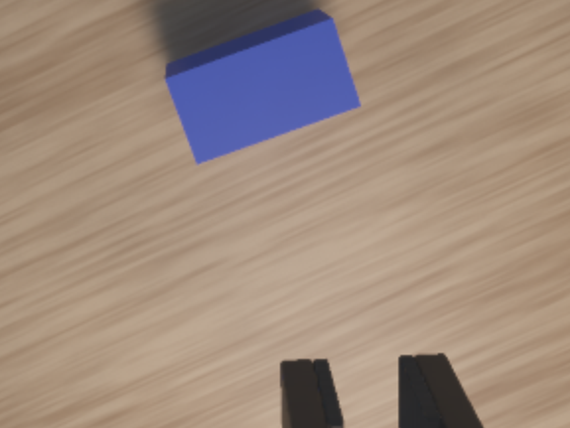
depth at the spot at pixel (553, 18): 390 mm
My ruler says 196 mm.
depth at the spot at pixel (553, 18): 196 mm
